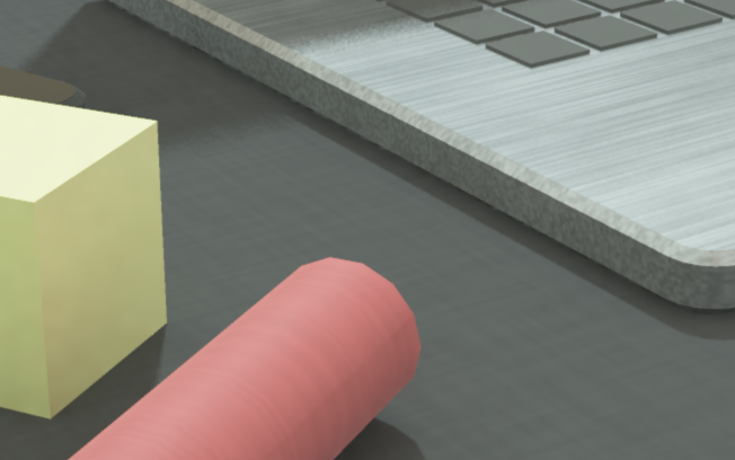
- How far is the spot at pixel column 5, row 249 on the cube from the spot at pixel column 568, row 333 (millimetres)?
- 97 millimeters
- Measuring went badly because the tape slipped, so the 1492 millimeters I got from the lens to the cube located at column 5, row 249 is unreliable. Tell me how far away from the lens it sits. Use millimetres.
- 309 millimeters
